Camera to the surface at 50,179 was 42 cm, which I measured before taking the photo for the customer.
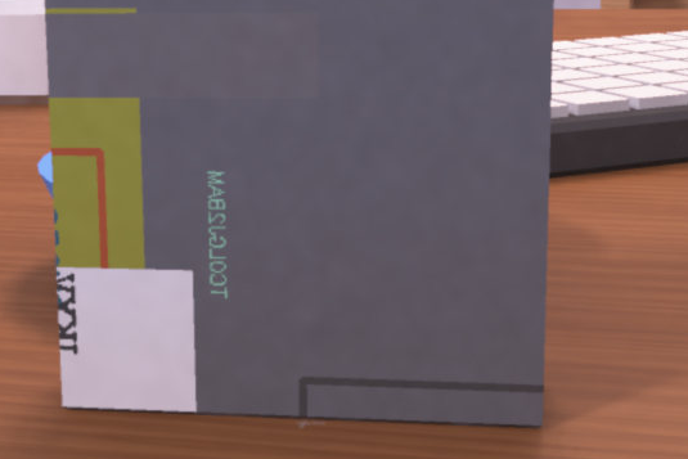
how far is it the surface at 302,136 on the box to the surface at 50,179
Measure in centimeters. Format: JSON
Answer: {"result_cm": 11.9}
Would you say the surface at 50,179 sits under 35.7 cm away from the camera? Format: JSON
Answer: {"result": false}
